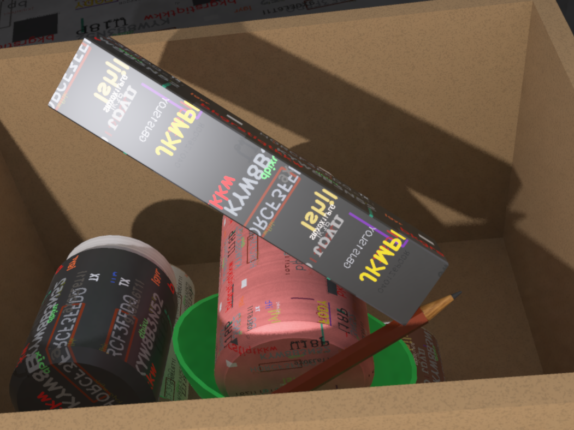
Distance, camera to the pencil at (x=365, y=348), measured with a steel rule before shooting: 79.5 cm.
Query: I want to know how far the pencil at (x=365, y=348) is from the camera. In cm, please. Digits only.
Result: 79.5
